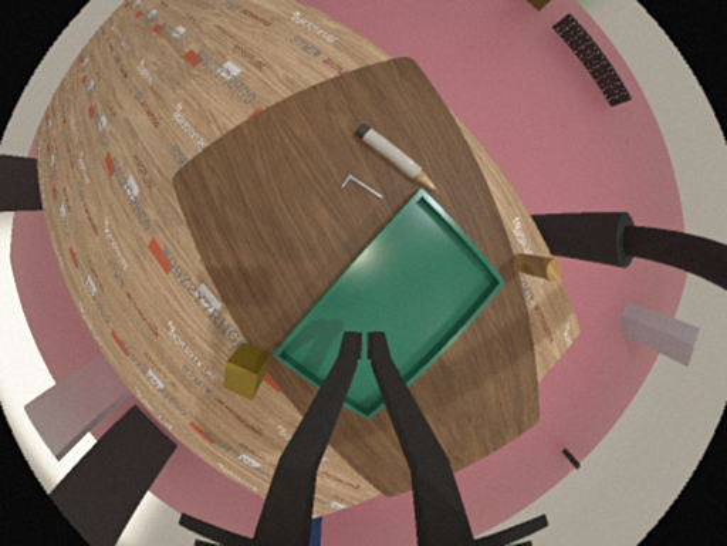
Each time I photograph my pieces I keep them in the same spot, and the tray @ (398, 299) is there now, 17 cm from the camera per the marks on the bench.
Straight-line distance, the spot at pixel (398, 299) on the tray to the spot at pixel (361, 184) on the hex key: 8 cm.
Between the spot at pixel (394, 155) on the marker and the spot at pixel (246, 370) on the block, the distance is 18 cm.
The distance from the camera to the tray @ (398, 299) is 17 cm.
